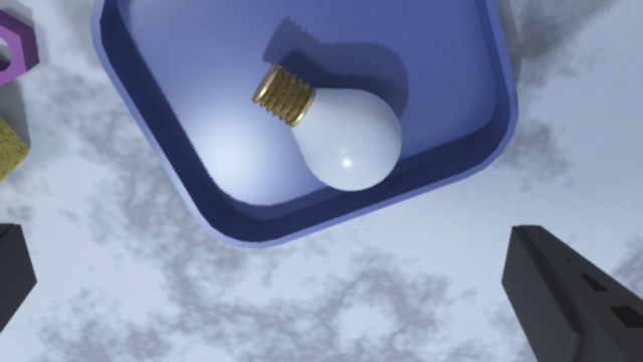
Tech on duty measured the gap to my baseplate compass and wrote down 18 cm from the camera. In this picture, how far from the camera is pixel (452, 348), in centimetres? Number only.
20.6
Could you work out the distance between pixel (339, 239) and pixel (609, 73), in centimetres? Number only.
9.4
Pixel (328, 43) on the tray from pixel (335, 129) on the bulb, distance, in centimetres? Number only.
2.8
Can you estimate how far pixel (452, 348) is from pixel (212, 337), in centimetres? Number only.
8.8
